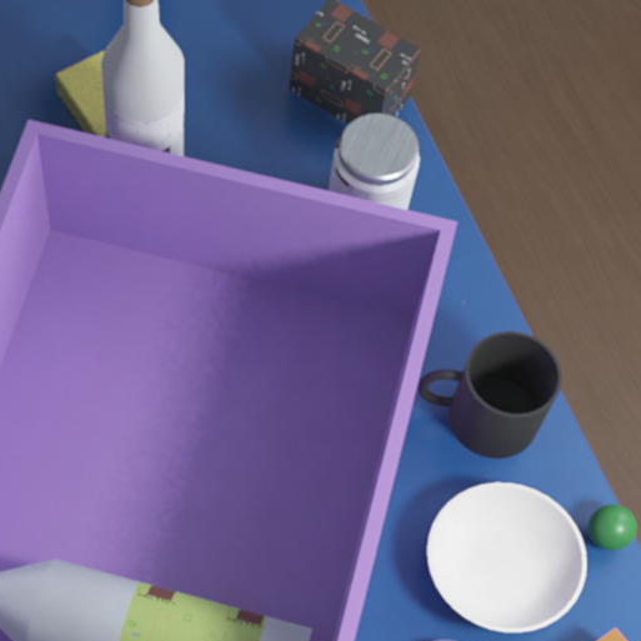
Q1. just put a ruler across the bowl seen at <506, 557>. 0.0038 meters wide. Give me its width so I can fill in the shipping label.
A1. About 0.14 meters, going by the photo. Is 0.0038 meters a typo?

